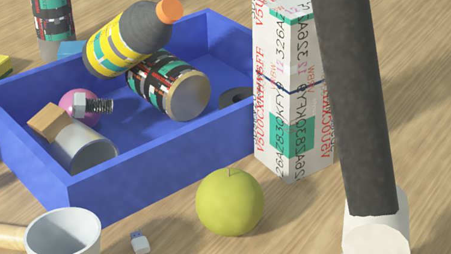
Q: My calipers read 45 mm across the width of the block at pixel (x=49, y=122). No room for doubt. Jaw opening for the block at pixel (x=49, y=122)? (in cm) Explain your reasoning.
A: Actual size ~ 4.5 cm (given)
No estimate is needed, so the answer is 4.5 cm.
